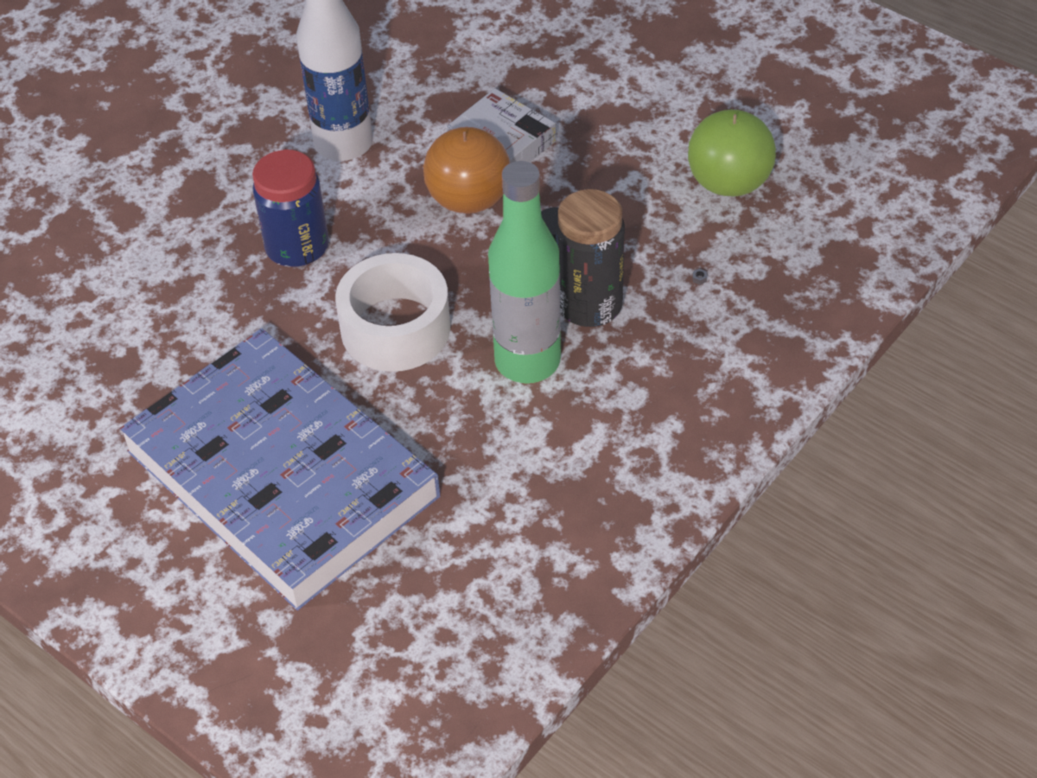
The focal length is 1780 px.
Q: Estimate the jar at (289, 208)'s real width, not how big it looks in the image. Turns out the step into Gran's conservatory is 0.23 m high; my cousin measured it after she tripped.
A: 0.06 m.
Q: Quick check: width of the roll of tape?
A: 0.1 m.
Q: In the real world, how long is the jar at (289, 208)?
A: 0.11 m.
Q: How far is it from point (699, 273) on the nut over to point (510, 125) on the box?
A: 0.25 m.
